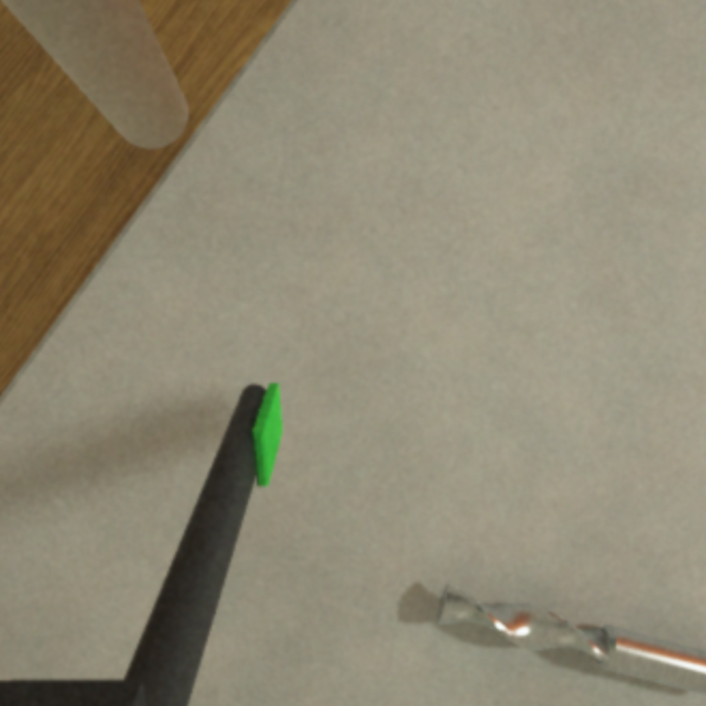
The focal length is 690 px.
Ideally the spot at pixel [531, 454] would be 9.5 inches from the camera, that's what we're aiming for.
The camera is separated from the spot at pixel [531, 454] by 8.2 inches.
